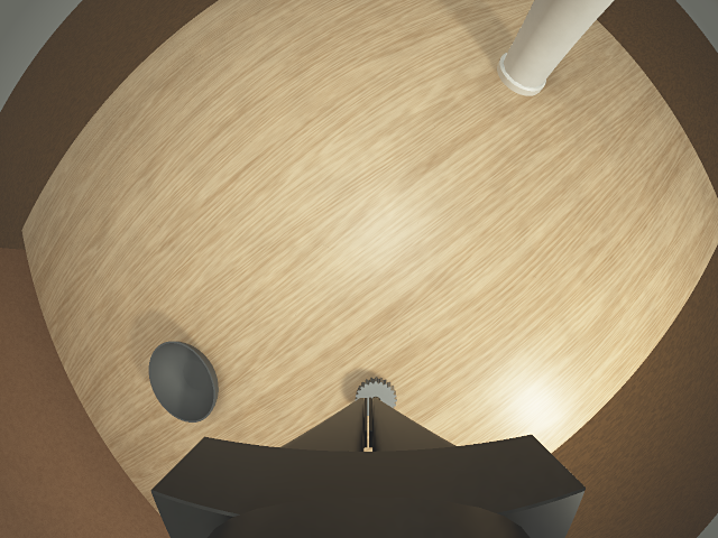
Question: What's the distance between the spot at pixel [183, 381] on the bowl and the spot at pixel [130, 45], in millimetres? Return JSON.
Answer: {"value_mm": 2414}

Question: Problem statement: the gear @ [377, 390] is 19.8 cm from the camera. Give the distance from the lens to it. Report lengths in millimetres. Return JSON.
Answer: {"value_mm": 198}

